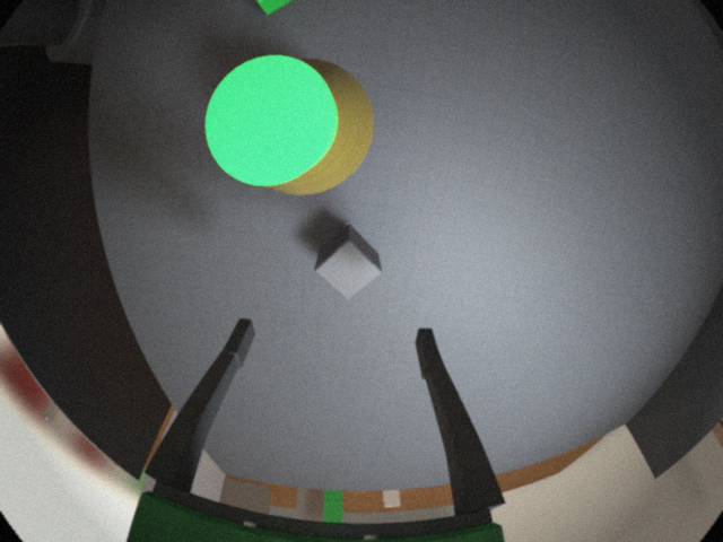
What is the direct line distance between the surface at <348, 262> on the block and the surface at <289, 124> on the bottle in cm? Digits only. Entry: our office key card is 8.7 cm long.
13.1
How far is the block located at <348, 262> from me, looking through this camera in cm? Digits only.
17.8
